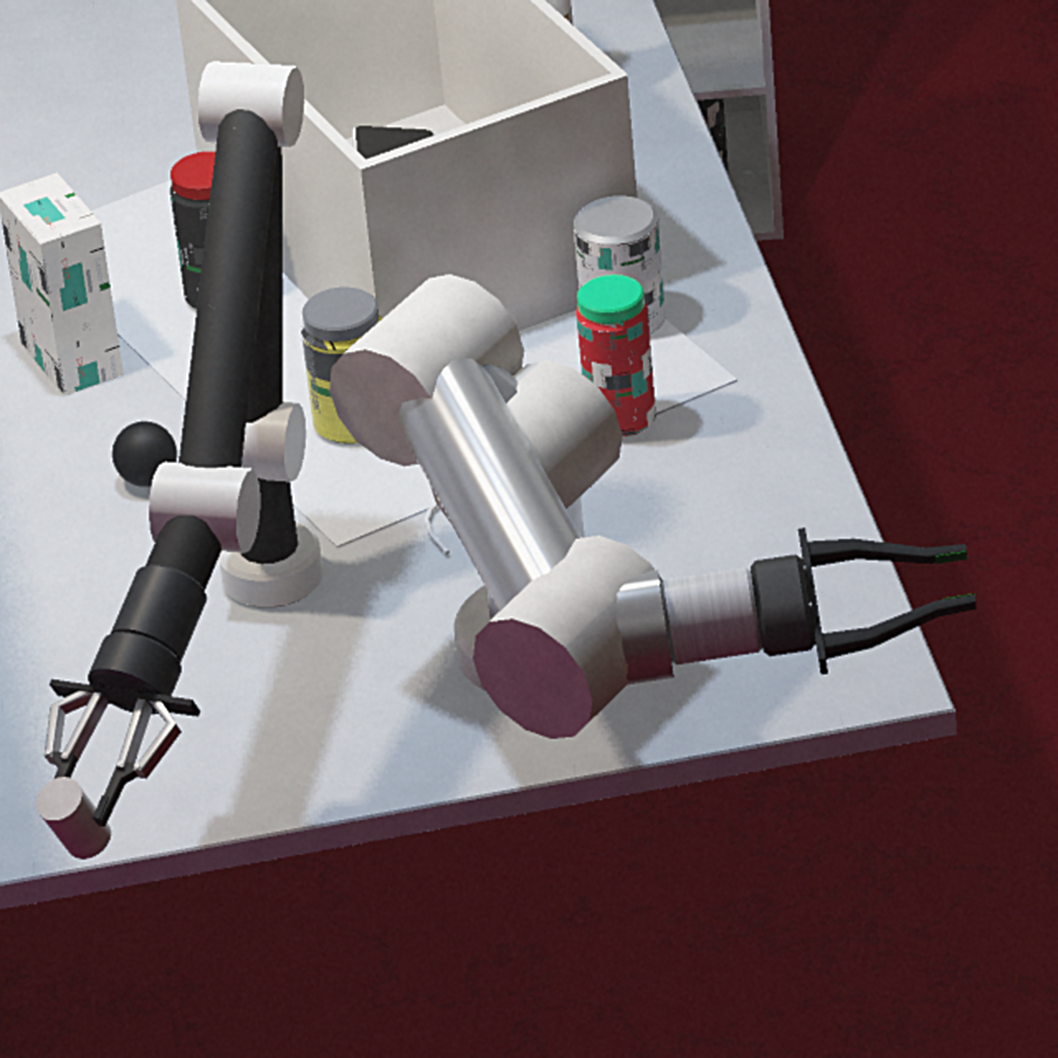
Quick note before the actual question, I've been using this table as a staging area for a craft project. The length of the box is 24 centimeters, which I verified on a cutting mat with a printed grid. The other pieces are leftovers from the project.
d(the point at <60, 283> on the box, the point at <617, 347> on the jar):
63 centimeters
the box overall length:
24 centimeters
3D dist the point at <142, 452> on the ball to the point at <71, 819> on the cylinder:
83 centimeters
